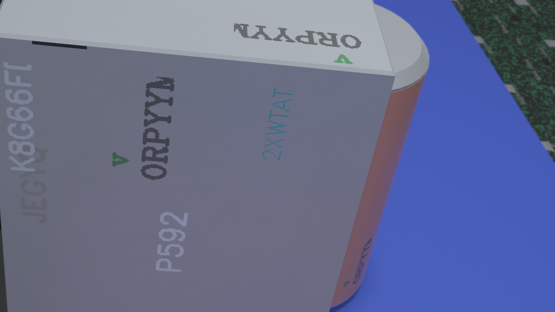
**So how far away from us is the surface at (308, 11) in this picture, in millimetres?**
218

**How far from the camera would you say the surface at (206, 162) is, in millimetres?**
214

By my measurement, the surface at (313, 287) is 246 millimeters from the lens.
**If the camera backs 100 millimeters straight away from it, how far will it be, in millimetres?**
346

